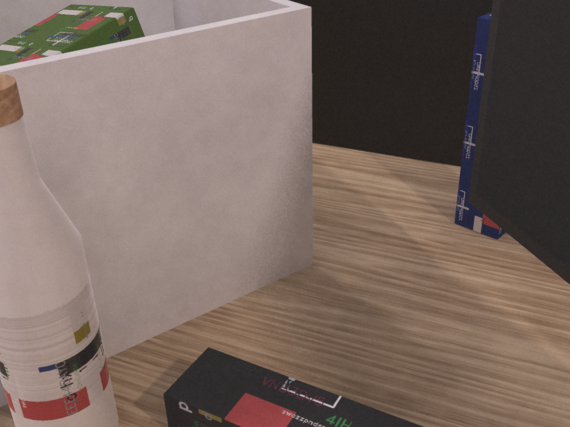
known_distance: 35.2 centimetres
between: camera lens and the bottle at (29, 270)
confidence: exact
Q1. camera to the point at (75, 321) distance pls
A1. 38.1 centimetres

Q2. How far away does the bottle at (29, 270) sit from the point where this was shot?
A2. 35.2 centimetres

